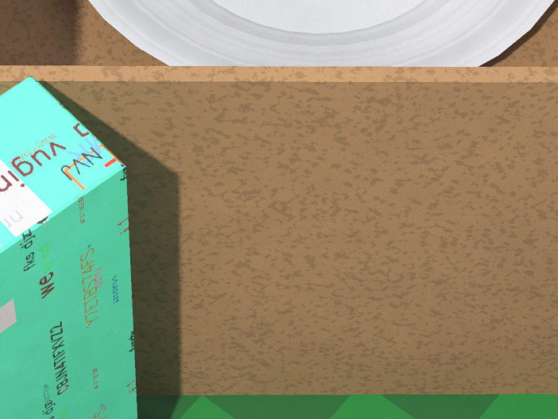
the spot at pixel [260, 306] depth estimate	23.6 in.
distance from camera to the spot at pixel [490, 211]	22 in.
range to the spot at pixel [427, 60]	27.8 in.
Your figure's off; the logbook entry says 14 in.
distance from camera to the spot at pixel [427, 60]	14 in.
